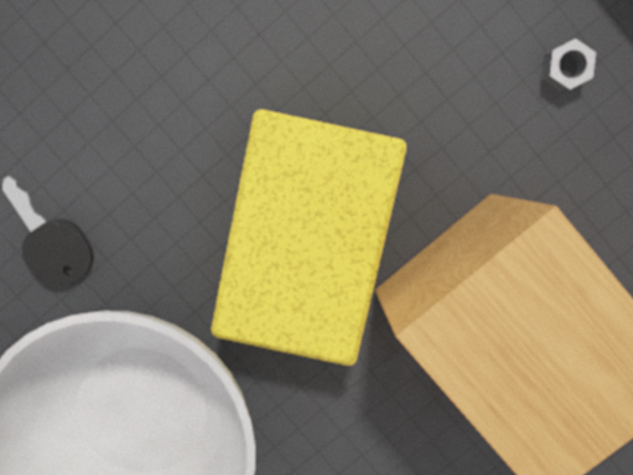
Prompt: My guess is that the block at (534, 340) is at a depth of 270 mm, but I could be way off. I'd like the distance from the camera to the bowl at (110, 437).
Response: Its depth is about 248 mm.

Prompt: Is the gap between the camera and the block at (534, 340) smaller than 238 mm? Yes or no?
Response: yes

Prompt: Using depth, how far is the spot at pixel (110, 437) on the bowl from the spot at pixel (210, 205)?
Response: approx 110 mm

